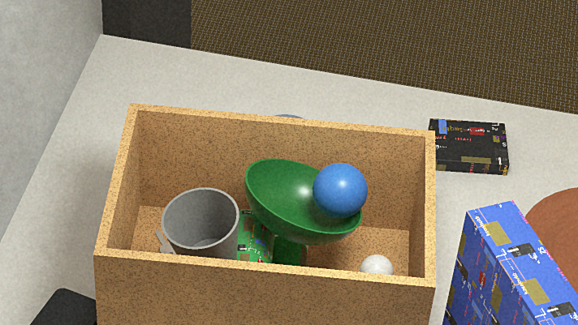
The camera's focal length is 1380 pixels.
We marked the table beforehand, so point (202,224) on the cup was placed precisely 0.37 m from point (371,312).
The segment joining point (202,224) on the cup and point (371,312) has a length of 0.37 m.
